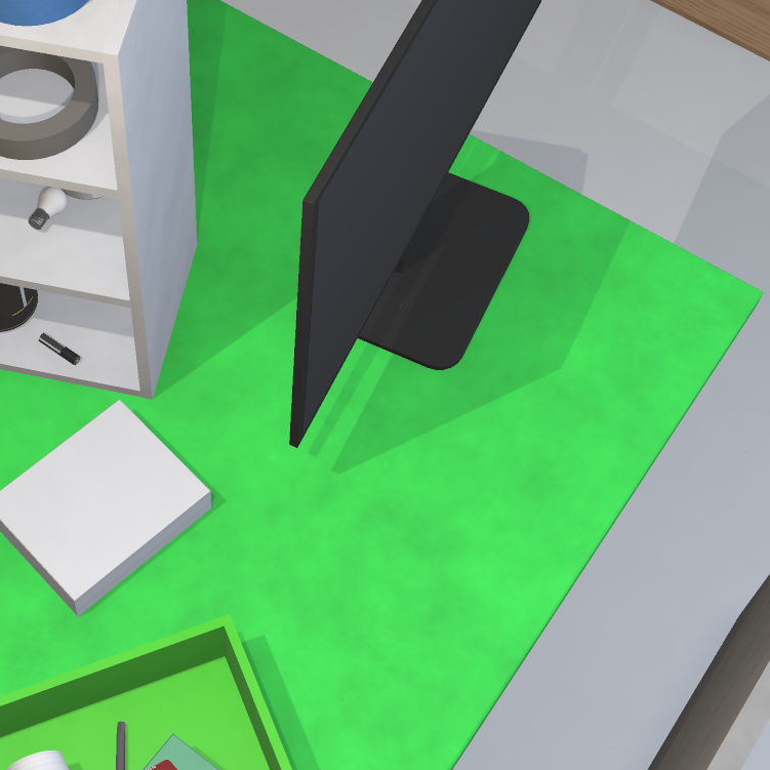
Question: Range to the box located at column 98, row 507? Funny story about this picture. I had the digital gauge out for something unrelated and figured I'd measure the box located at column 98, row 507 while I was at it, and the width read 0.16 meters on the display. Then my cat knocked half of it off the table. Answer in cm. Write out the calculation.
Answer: Physical size = 16.0 cm, as given
Edges: (29, 561), (167, 448)
Apparent size = √((167 - 29)² + (561 - 448)²) = 178 px
Focal length ≈ 1600 px
Distance = focal length · physical size / apparent size = 1600 · 16.0 / 178 = 143.8 cm
